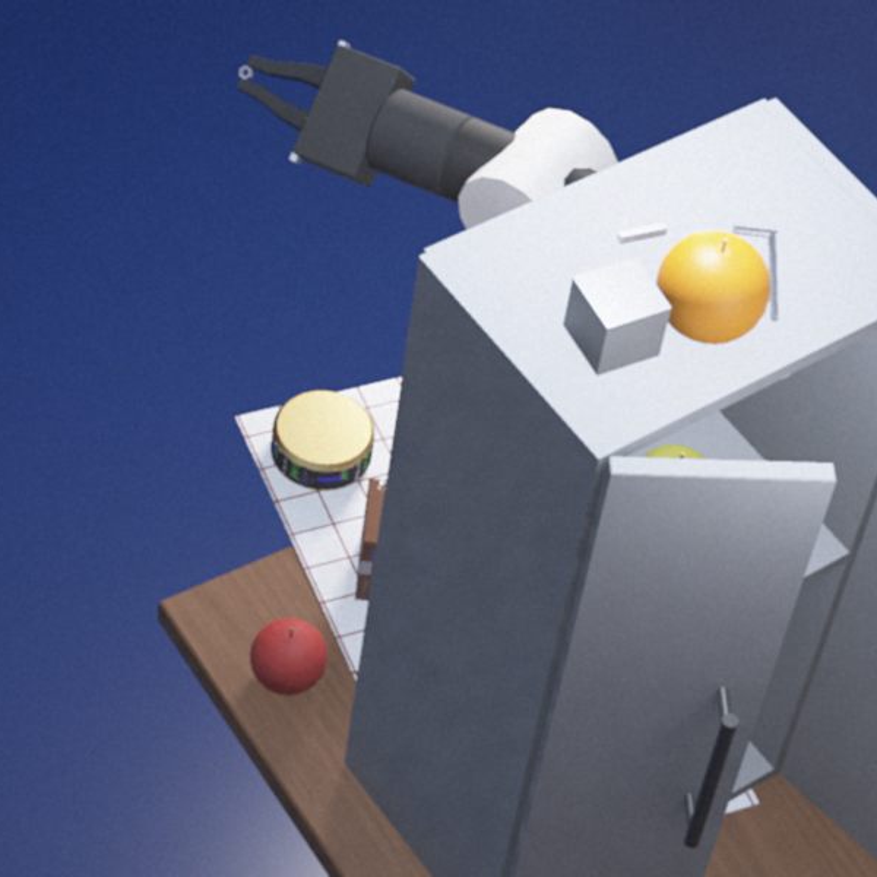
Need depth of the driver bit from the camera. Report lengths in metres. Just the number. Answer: 1.9
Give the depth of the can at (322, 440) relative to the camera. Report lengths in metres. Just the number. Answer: 2.46
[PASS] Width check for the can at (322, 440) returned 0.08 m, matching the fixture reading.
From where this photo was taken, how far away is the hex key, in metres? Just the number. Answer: 1.81
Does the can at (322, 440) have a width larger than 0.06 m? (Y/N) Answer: Y
